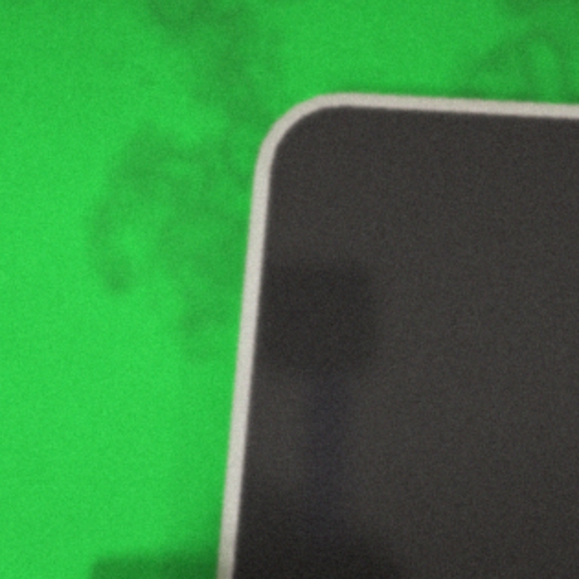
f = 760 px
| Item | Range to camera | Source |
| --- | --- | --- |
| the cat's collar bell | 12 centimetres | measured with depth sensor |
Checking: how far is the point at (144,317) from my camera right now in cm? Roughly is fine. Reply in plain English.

Its depth is about 11 centimetres.

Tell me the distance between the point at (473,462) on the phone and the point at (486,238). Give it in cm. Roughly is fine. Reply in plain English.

Around 3 centimetres, point to point.

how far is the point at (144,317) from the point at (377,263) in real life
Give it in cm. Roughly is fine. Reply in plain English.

The distance is about 3 centimetres.

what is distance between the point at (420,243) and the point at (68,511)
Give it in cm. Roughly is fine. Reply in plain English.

It's about 6 centimetres.

